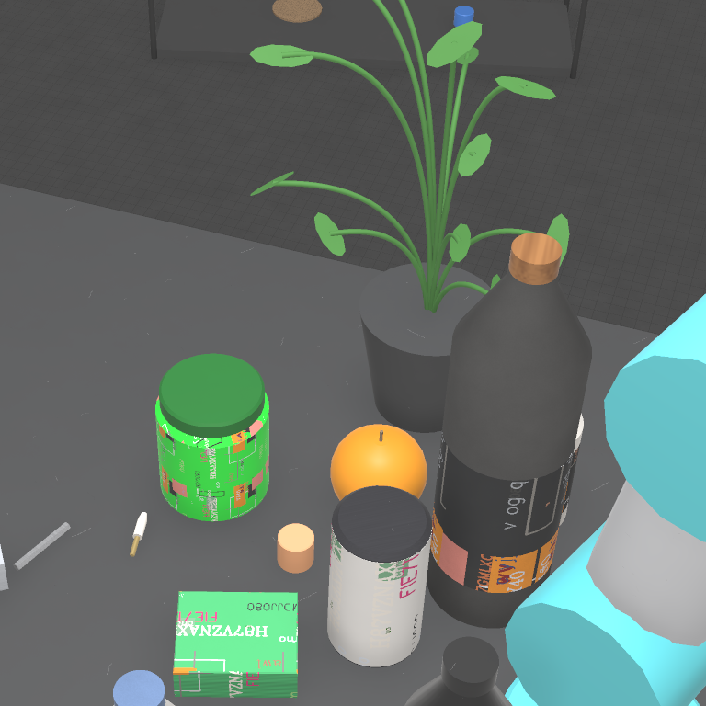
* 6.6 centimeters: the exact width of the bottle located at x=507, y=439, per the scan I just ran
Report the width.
6.6 centimeters
